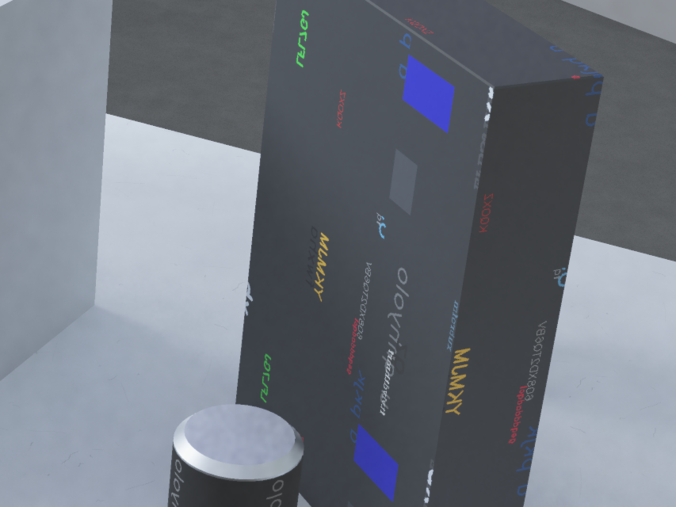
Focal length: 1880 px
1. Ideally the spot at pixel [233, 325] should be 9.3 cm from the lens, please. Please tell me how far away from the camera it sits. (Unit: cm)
111.2 cm
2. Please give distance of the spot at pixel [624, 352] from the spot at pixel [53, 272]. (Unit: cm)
34.5 cm
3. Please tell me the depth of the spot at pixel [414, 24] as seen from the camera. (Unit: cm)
81.5 cm
